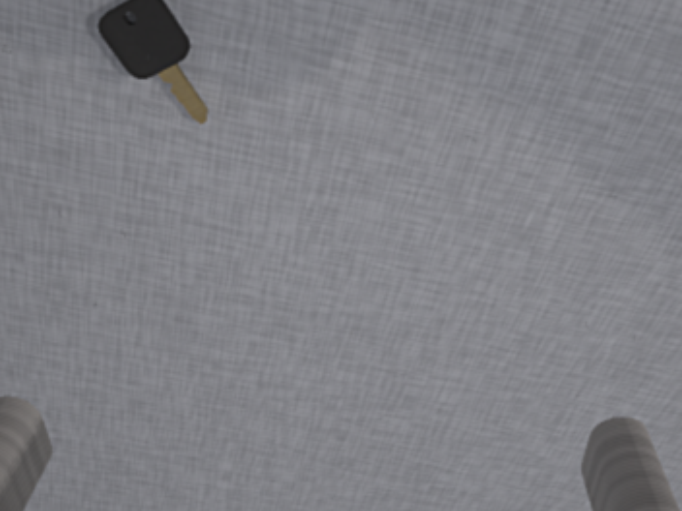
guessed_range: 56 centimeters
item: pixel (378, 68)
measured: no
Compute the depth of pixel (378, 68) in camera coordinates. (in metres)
0.218 metres
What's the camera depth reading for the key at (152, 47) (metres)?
0.213 metres
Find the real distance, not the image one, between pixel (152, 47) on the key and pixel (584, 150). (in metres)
0.145 metres
